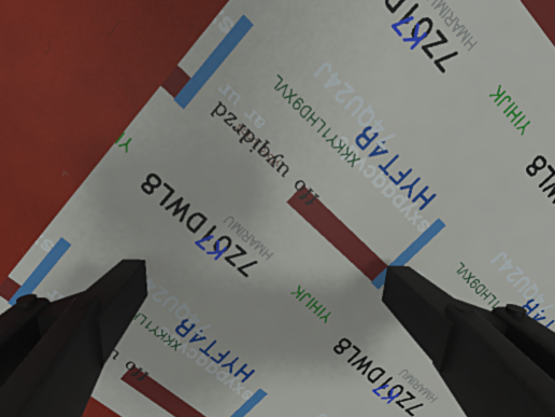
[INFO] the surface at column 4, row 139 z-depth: 10.6cm
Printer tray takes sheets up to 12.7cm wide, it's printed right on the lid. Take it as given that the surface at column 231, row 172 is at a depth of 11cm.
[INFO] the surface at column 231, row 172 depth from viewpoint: 11cm
